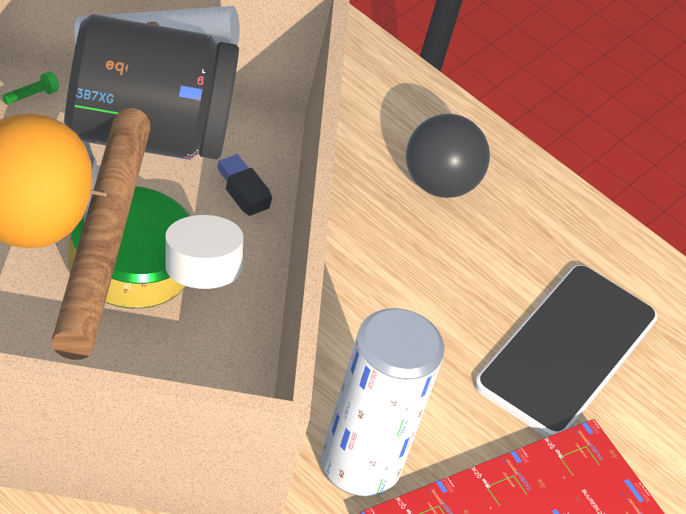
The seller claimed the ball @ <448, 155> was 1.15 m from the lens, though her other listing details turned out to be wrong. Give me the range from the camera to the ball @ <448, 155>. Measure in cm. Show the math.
Physical span: about 6.0 cm
Edges: (417, 126), (477, 185)
Apparent span = sqrt((477 - 417)^2 + (185 - 126)^2) = 84 px
Focal length: about 2110 px
Depth = focal length * physical span / apparent span = 2110 * 6.0 / 84 = 150.7 cm
